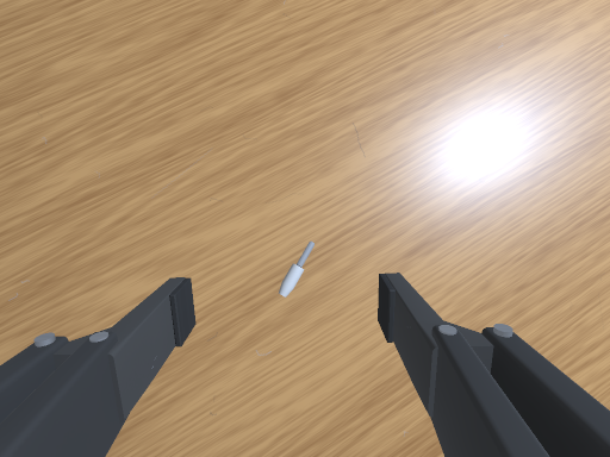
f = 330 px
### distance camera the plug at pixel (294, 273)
20.4 centimetres

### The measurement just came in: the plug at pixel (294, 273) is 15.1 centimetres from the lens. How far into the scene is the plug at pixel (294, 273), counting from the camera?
15.1 centimetres

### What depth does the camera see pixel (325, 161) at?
16.7 centimetres

